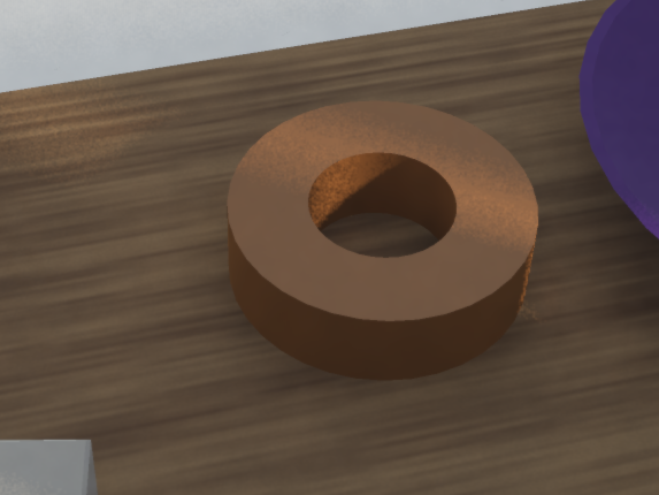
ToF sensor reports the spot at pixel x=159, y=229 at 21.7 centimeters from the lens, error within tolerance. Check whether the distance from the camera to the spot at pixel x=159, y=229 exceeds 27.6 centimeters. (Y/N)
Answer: N
